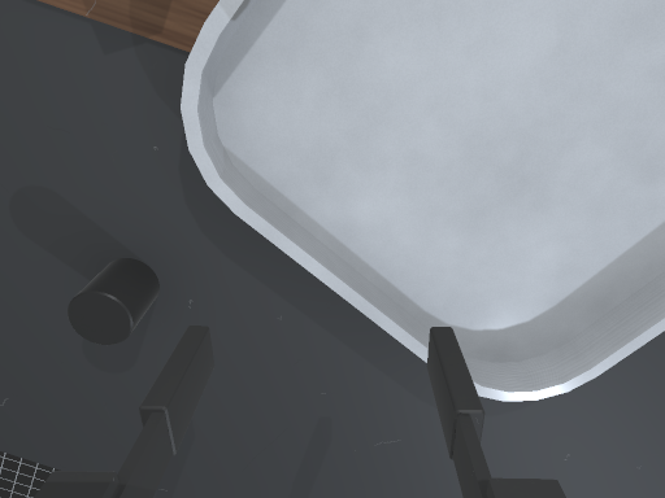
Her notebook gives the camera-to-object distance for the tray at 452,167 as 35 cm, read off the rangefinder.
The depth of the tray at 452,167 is 35 cm.
